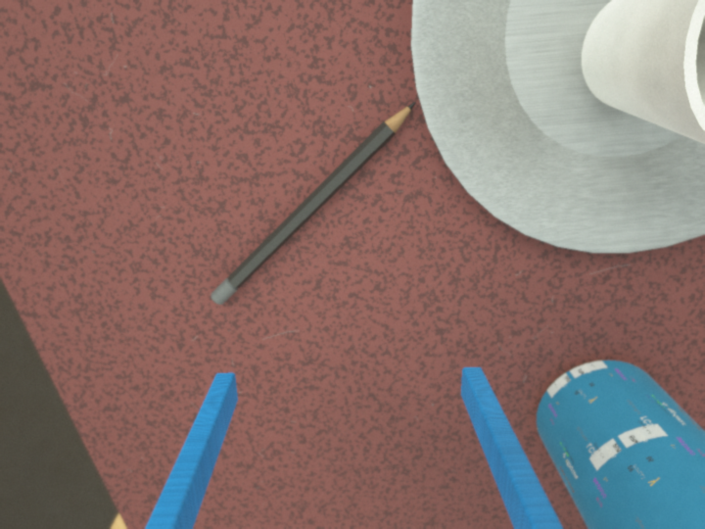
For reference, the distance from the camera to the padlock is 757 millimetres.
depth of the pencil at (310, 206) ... 229 millimetres
